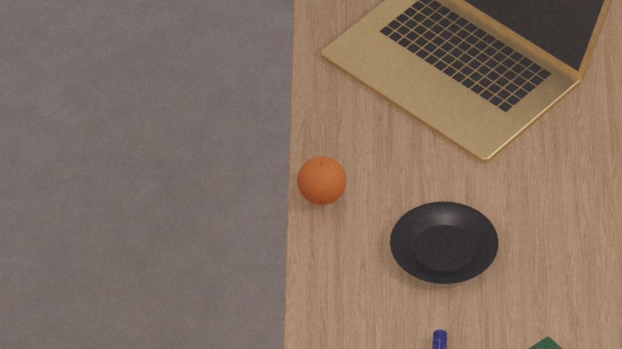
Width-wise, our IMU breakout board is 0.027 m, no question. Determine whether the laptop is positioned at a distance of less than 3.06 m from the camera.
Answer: Nope.
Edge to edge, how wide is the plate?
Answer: 0.16 m.
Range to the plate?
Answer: 4.42 m.
